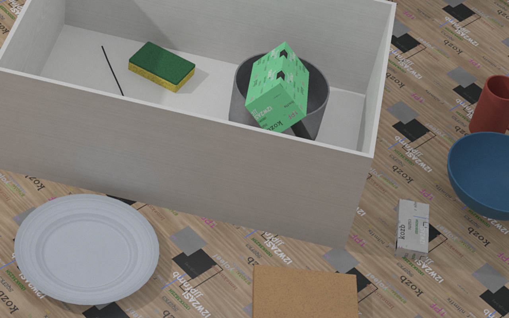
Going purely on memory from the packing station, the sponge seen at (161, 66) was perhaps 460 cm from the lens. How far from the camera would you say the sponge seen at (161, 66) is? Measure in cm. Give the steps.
Real size ≈ 11.0 cm
Edges: (135, 53), (188, 80)
Size in pixels = √((188 − 135)² + (80 − 53)²) = 59 px
Focal length ≈ 1170 px
Depth = focal length × real size ÷ size in pixels = 1170 × 11.0 ÷ 59 = 218.1 cm
